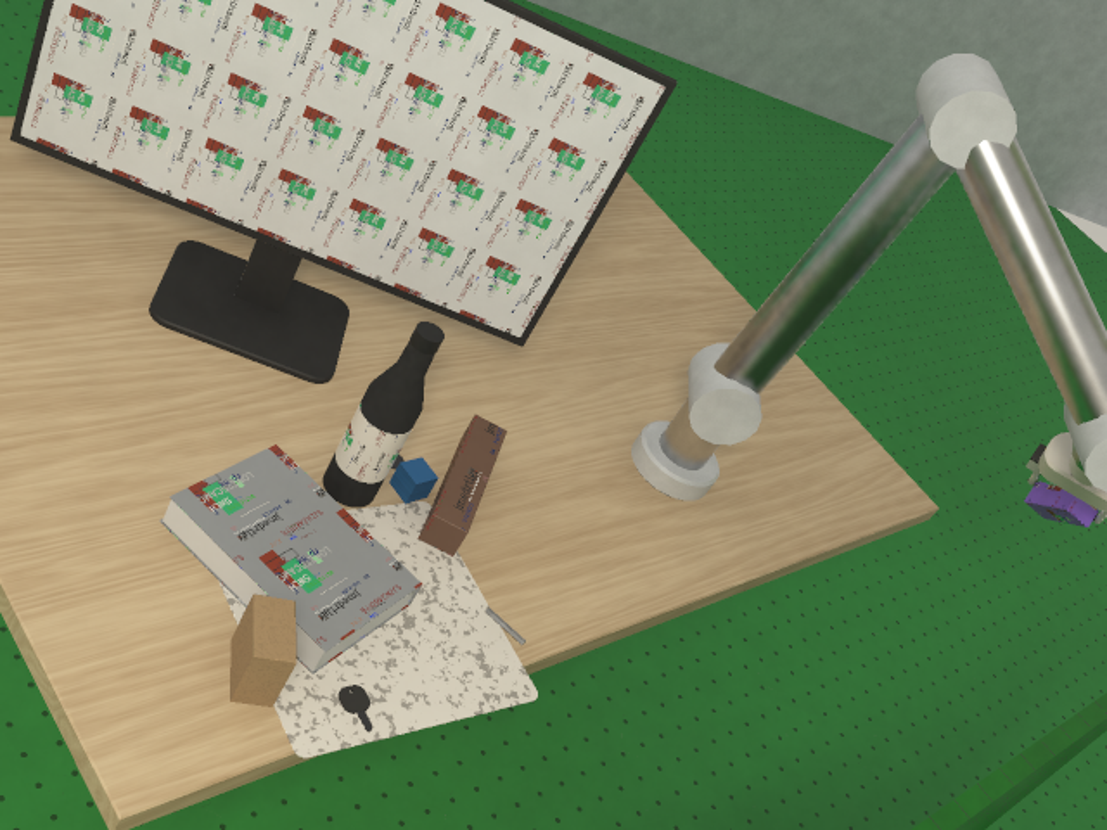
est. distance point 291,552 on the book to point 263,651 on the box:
16 centimetres
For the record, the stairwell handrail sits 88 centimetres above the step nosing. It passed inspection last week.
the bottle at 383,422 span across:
6 centimetres
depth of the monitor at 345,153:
142 centimetres
